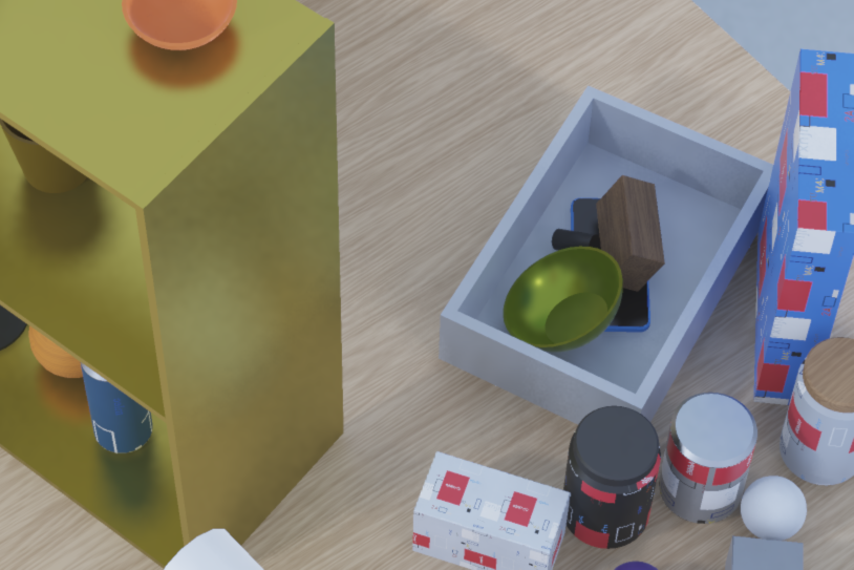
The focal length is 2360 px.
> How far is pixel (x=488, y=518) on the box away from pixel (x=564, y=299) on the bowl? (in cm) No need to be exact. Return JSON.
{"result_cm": 28}
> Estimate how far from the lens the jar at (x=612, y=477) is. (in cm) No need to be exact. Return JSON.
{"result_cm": 197}
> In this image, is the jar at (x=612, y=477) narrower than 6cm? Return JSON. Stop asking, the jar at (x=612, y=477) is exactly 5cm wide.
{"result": true}
